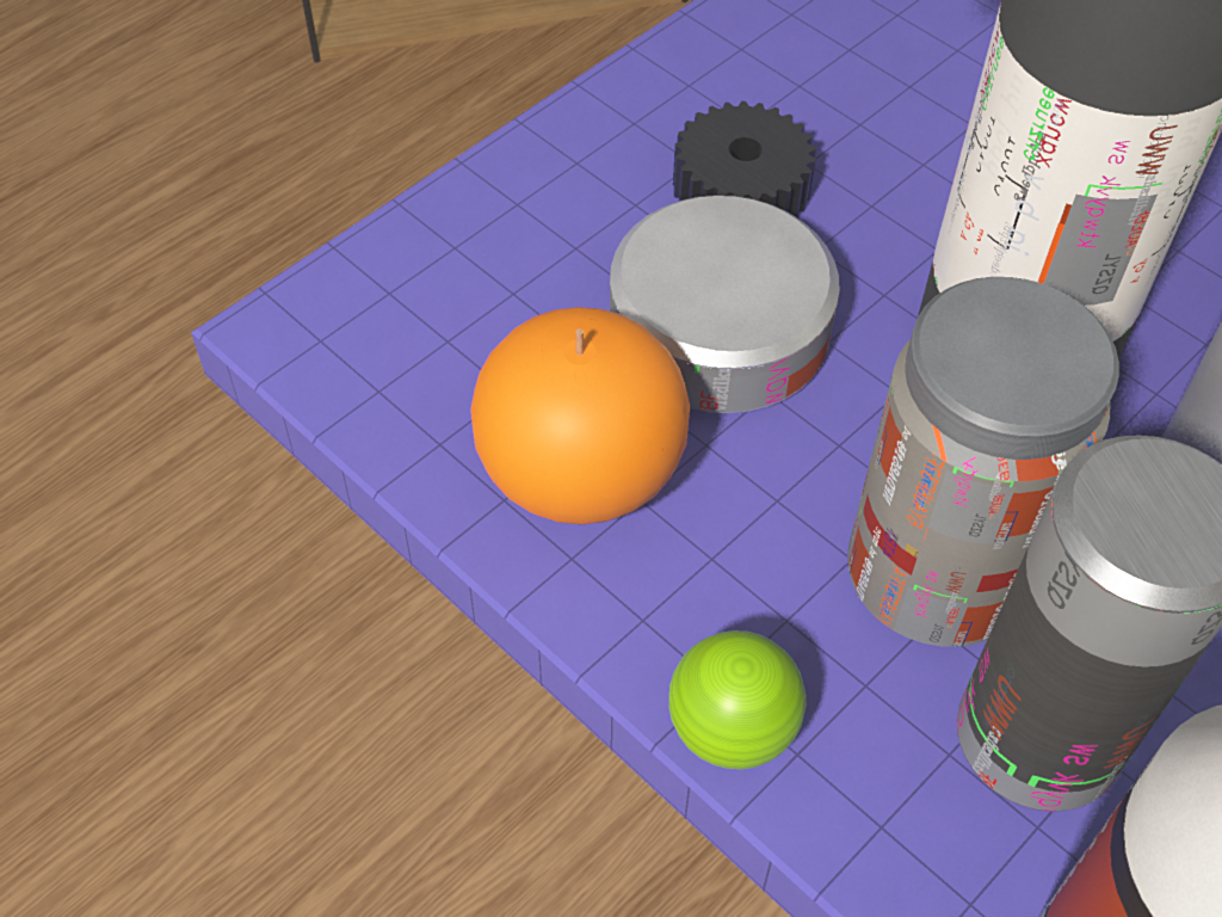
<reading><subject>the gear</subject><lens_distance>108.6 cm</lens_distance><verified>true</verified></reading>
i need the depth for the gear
108.6 cm

